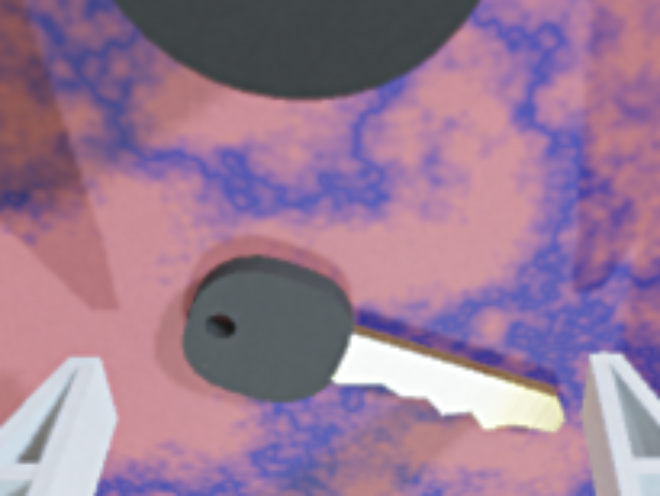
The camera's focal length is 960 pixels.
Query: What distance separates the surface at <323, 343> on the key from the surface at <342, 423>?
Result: 19 millimeters
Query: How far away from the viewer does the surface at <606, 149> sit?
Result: 112 millimeters
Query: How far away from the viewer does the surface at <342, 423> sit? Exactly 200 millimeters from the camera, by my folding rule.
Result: 200 millimeters
